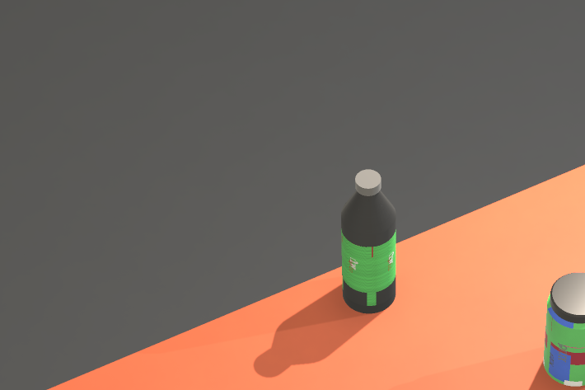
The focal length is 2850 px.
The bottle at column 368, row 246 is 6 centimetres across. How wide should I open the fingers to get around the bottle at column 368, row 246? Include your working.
Actual size ~ 6.0 cm, as given
There's nothing to calculate: the width is 6.0 cm.
